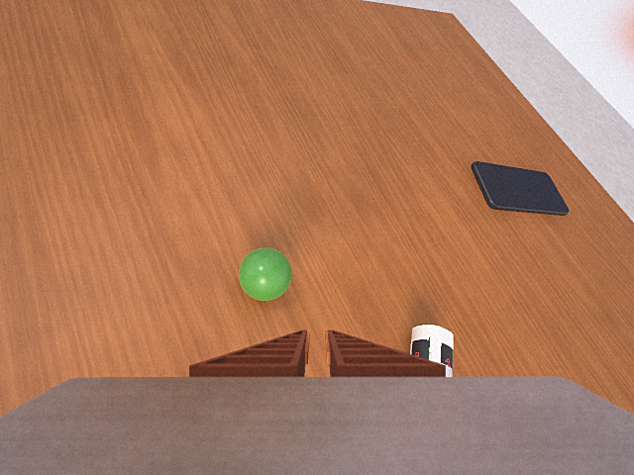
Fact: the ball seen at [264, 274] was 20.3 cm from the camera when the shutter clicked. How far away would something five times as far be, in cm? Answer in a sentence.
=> That comes to 101.5 cm.
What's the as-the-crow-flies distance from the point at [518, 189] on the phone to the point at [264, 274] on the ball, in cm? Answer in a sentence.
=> I get 35.4 cm.
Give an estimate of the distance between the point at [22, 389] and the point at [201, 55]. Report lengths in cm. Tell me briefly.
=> 30.6 cm
